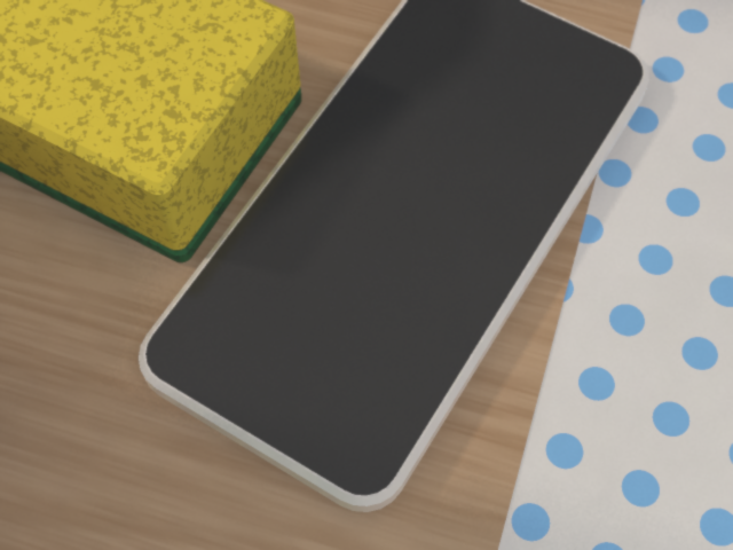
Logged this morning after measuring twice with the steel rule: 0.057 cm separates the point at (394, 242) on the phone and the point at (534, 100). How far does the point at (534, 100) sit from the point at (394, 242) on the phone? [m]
Roughly 0.057 meters. The 0.057 cm figure must have the wrong number or unit.

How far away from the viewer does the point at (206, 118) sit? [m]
0.271 meters

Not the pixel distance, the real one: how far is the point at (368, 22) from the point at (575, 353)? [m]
0.115 meters

